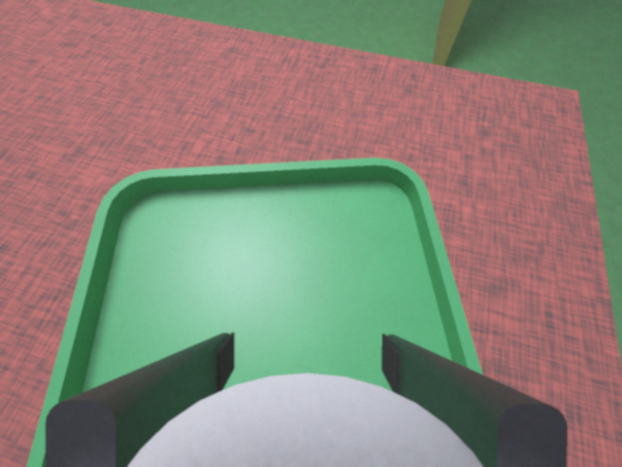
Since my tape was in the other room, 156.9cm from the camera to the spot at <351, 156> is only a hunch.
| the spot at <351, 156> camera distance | 24.5cm. |
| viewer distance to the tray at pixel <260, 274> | 19.7cm. |
